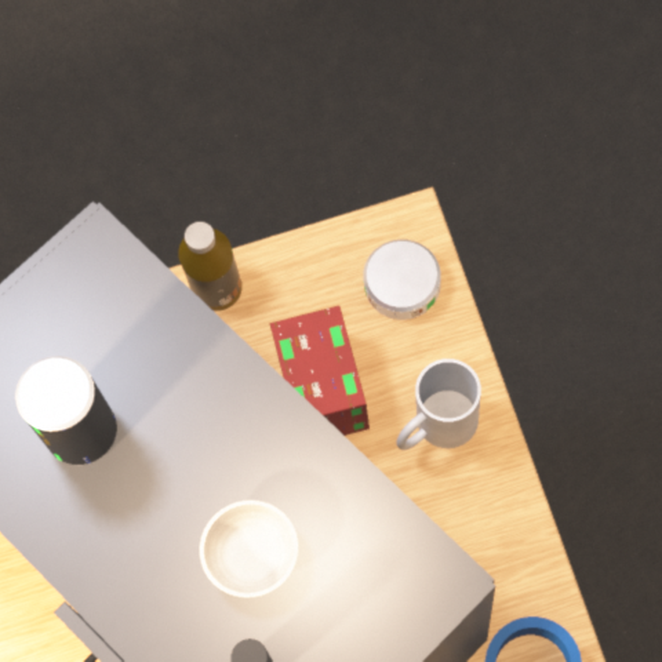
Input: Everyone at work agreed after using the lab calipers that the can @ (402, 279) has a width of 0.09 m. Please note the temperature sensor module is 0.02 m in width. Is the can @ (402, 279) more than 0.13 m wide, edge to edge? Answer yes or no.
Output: no
